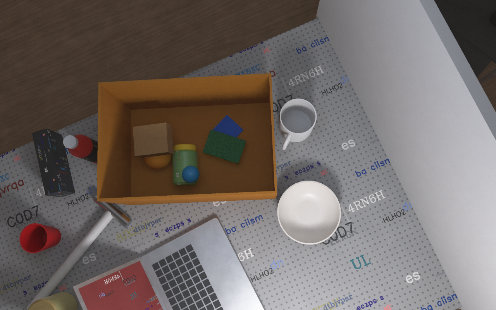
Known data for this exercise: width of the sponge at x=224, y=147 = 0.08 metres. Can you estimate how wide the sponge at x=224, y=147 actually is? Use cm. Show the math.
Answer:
True size = 8.0 cm (from the question)
There's nothing to calculate: the width is 8.0 cm.
